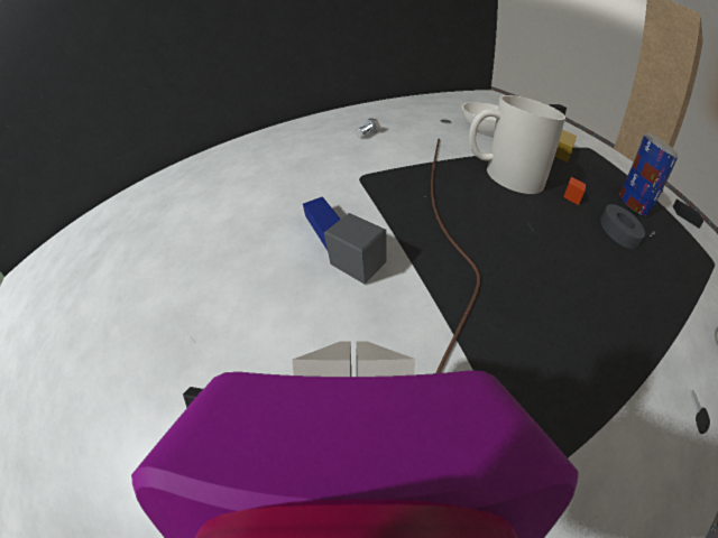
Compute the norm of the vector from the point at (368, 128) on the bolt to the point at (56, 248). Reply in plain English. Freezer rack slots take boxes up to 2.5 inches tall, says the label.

Close to 26.6 inches.

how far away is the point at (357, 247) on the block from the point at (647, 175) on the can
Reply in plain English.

Close to 17.4 inches.

